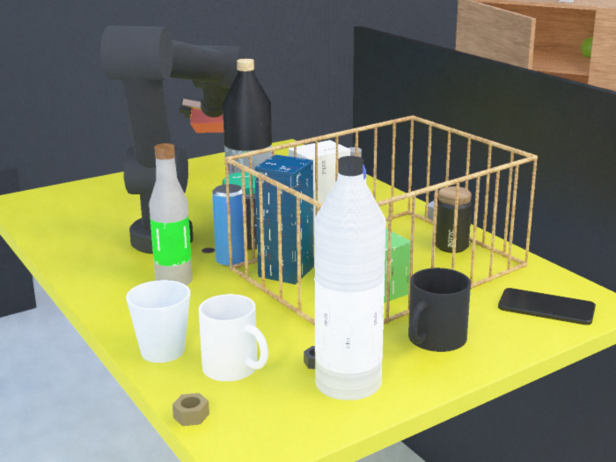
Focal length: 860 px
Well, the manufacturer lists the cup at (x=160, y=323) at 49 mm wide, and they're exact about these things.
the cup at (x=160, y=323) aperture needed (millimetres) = 49
